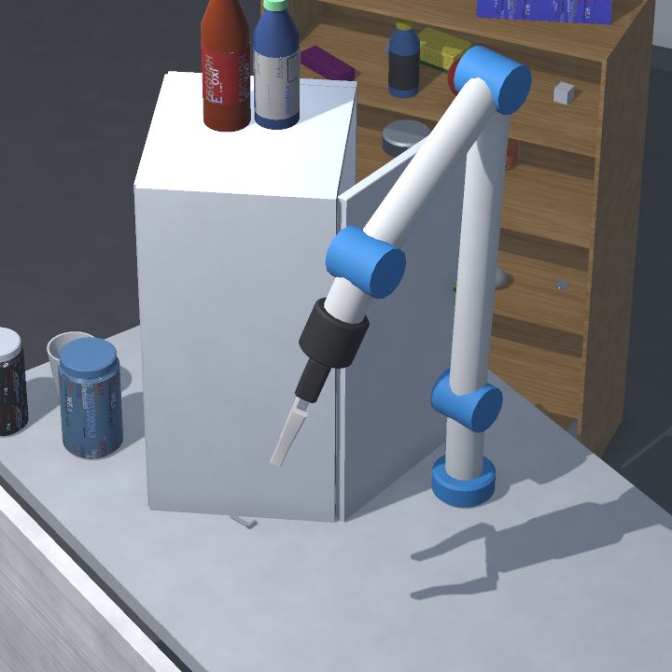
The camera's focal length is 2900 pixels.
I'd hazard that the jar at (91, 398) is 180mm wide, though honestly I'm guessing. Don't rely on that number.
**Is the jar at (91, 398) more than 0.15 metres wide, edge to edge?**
no

